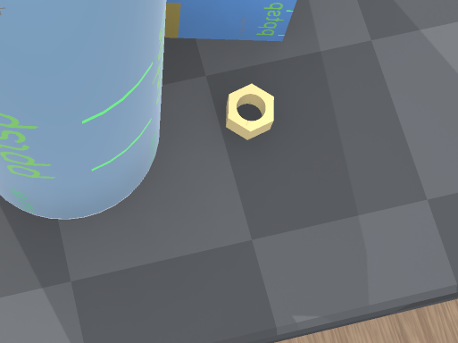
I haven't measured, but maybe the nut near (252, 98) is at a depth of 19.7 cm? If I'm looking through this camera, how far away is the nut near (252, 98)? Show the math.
Physical span ~ 1.3 cm
Edge pixels: (226, 112), (273, 112)
Span in the image = 273 - 226 = 47 px
Focal length ~ 760 px
Depth = focal length * physical span / span in the image = 760 * 1.3 / 47 = 21.0 cm
